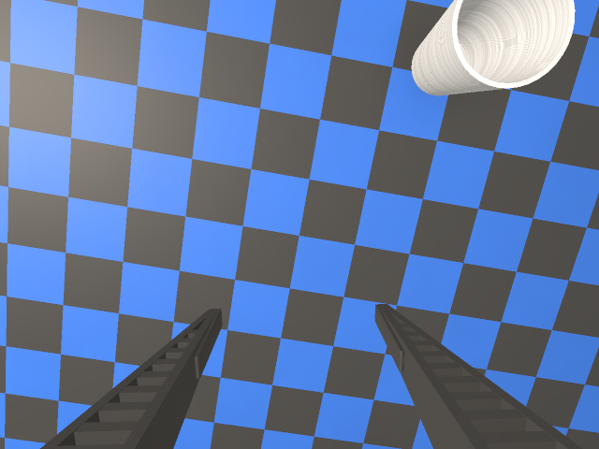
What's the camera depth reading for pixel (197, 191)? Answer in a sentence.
The range from the camera to pixel (197, 191) is 13.7 inches.
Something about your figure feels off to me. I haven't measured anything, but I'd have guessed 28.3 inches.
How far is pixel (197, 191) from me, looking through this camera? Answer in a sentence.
The distance between the lens and pixel (197, 191) is 13.7 inches.
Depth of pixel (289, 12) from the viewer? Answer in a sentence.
In camera coordinates, pixel (289, 12) has a depth of 12.5 inches.
